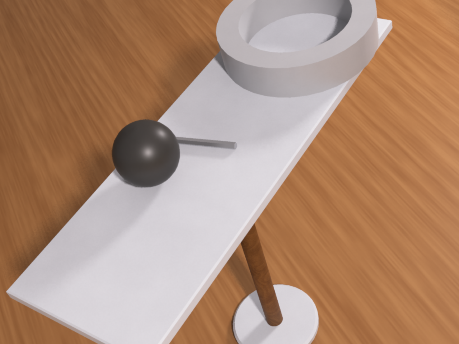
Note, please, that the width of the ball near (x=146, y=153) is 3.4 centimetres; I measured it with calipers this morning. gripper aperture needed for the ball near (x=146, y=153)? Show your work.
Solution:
Real size: about 3.4 cm, as given
No estimate is needed, so the answer is 3.4 cm.
